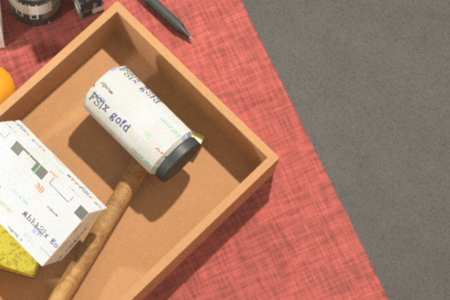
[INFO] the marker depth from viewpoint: 2.1m.
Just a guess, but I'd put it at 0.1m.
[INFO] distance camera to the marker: 2.1m.
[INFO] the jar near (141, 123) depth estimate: 2m.
